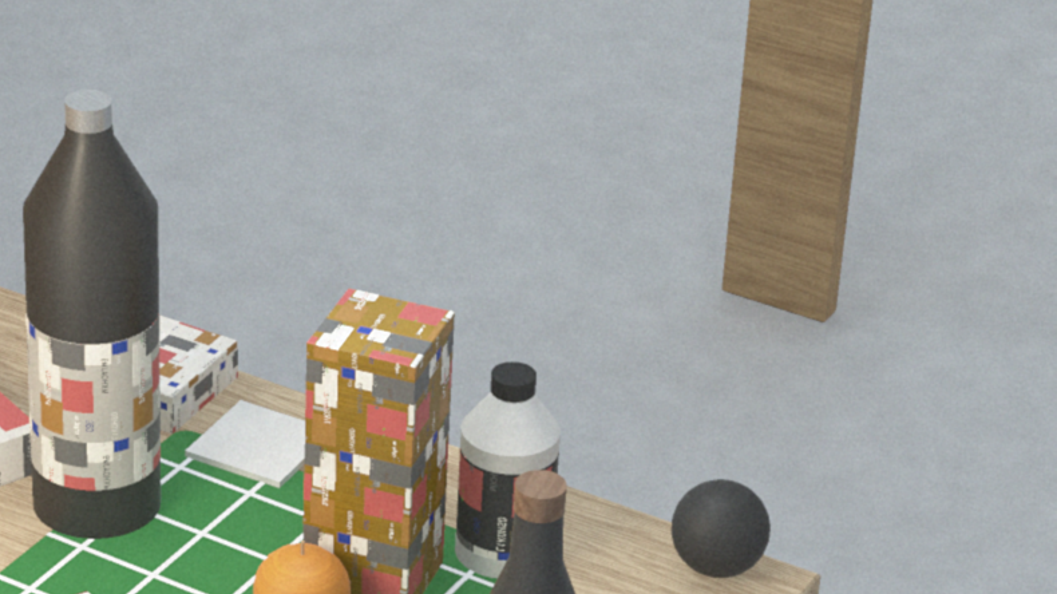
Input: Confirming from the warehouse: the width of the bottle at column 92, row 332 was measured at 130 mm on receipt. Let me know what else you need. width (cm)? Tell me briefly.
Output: The width across the bottle at column 92, row 332 works out to 13 centimeters.
